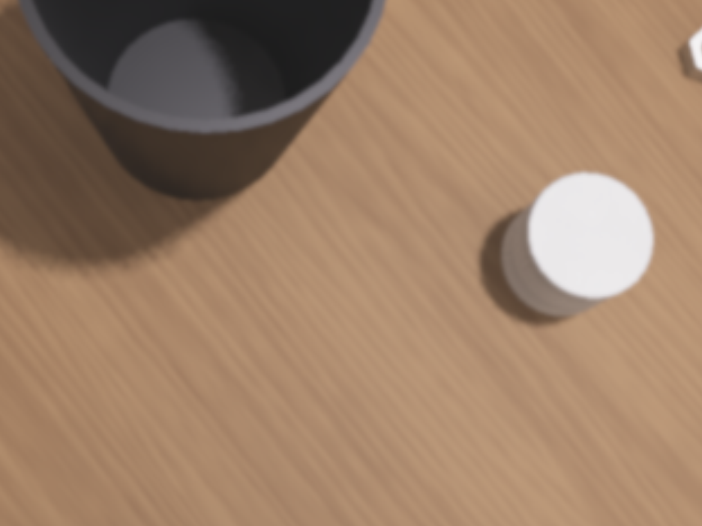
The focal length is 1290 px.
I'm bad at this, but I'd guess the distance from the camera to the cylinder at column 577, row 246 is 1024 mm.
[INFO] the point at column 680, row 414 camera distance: 415 mm
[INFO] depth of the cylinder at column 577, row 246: 387 mm
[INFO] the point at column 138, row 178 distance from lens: 399 mm
